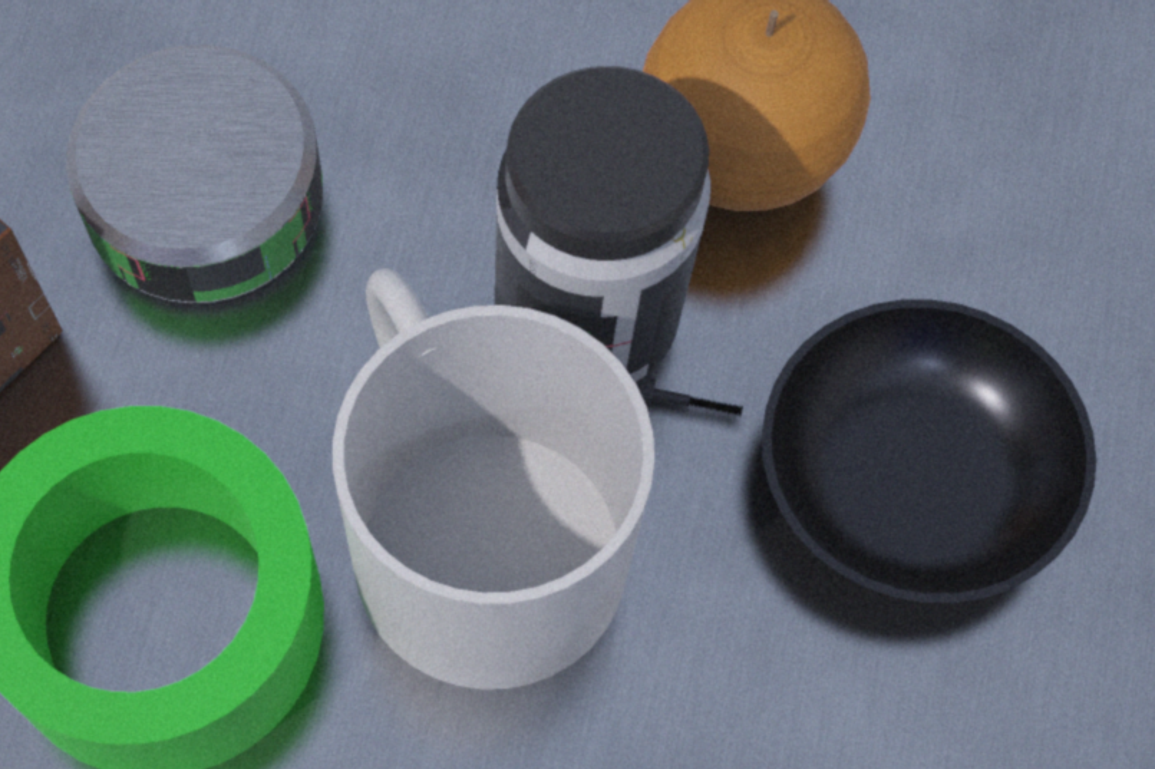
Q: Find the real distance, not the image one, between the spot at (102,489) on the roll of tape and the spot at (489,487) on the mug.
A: 12.6 centimetres
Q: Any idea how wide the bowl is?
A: 10.3 centimetres
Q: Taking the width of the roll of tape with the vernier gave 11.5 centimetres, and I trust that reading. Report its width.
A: 11.5 centimetres
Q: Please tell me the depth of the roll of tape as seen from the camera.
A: 56.7 centimetres
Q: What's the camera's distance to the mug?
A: 58.2 centimetres
